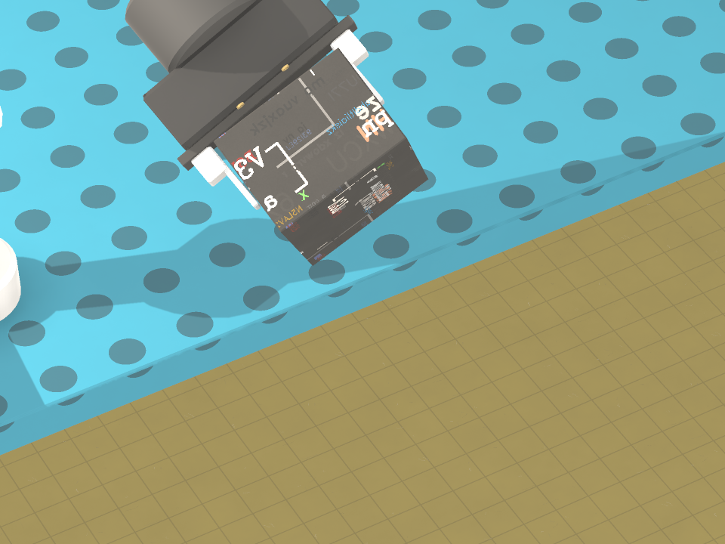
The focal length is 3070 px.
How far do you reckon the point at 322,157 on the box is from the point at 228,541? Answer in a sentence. Going straight from the point at 322,157 on the box to the point at 228,541 covers 1.37 metres.
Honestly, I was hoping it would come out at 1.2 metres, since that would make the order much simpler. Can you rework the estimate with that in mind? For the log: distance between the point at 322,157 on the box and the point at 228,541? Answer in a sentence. A string stretched from the point at 322,157 on the box to the point at 228,541 would measure 1.37 metres.
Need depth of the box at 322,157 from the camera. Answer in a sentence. The box at 322,157 is at a depth of 1.71 metres.
